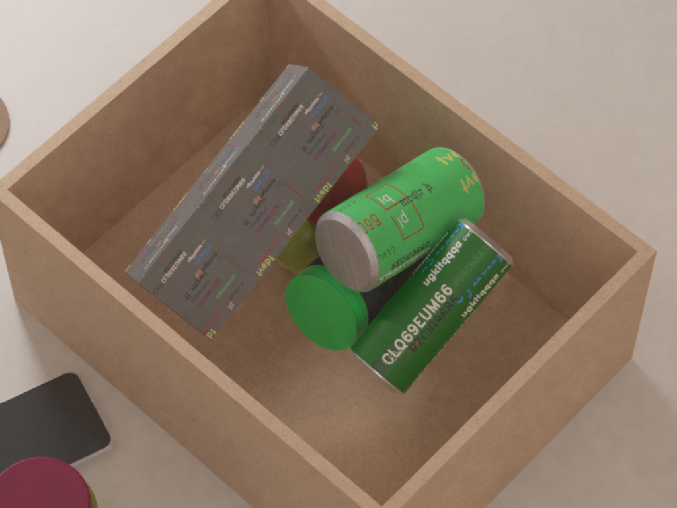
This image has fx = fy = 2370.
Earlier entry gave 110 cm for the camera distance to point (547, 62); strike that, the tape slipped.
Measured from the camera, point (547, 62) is 204 cm away.
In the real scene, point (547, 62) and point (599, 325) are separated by 36 cm, point to point.
